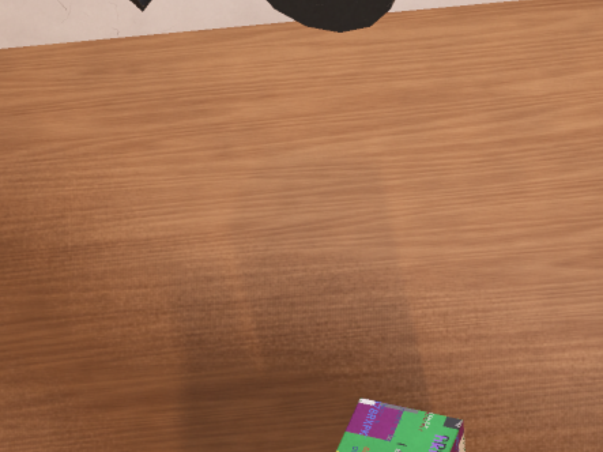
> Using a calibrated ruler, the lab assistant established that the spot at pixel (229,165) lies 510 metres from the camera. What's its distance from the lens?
That 510 metres doesn't fit this picture. I'd estimate 2.59 metres.
